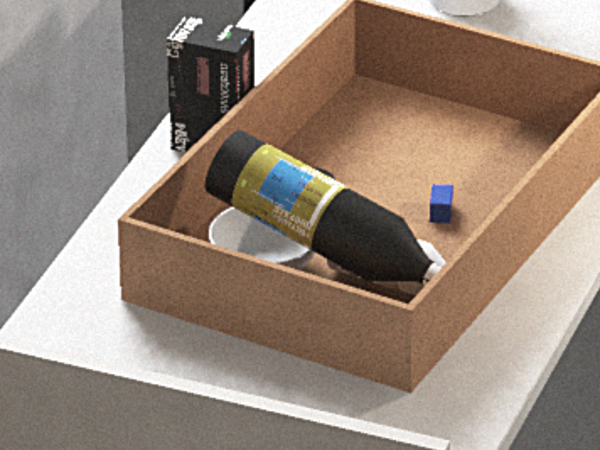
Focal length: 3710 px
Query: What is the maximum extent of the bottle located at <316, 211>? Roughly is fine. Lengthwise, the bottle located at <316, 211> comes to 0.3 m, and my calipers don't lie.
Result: 0.3 m
